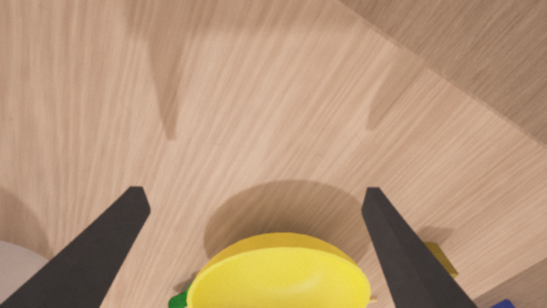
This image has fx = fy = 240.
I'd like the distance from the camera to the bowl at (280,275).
about 8 in
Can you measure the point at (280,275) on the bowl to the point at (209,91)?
about 6.3 in
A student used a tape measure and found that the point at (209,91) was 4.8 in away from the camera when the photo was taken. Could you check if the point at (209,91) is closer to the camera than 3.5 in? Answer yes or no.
no
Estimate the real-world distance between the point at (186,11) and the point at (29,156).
about 4.8 in
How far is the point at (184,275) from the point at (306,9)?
about 8.3 in
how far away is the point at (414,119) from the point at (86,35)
about 6.5 in
